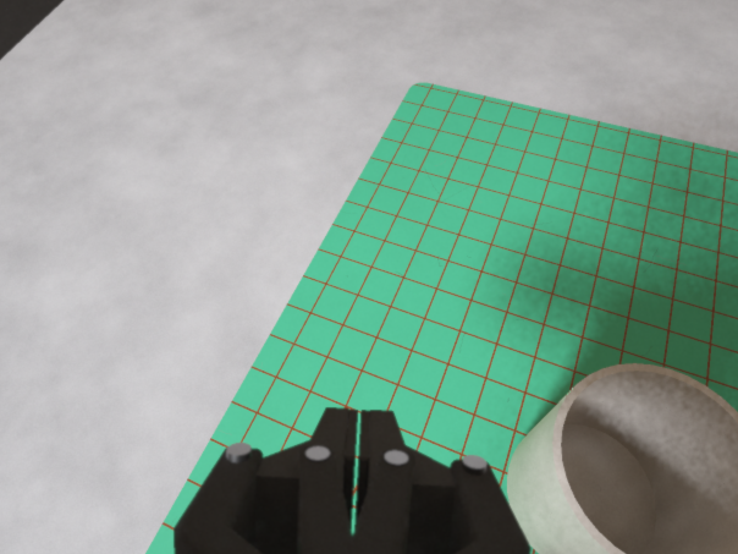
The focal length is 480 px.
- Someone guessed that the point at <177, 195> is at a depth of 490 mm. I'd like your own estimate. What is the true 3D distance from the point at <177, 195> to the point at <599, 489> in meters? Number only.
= 0.338
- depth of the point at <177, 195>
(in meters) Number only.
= 0.37
